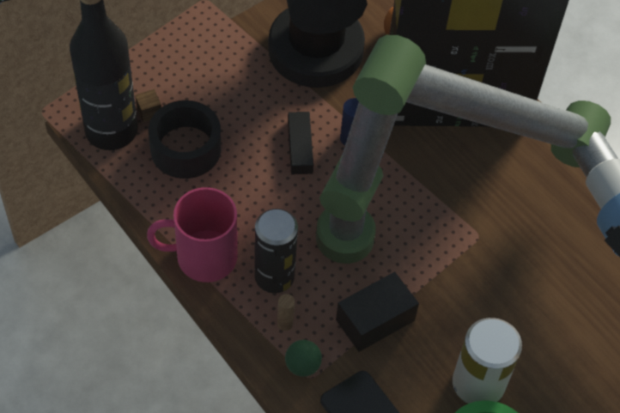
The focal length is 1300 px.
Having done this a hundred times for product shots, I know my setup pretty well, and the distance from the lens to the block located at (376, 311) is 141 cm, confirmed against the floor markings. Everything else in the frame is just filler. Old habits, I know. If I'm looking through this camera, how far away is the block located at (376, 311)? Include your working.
Distance ≈ 141.0 cm (your figure)
There's nothing to calculate: the depth is 141.0 cm.
